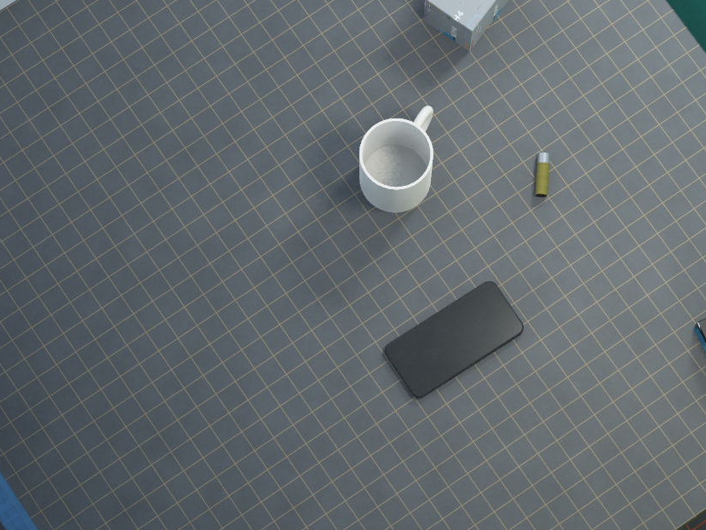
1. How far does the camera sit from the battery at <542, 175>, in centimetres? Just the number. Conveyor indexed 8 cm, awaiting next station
288
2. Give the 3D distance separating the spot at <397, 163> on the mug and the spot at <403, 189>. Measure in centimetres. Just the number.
11
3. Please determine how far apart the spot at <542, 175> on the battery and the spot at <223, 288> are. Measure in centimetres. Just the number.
39
